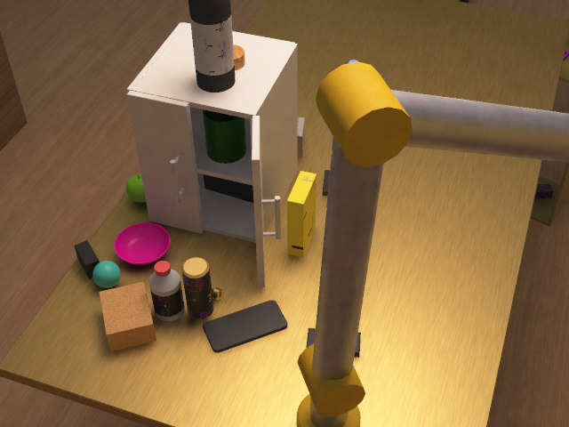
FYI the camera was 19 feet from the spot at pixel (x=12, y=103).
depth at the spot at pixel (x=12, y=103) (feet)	19
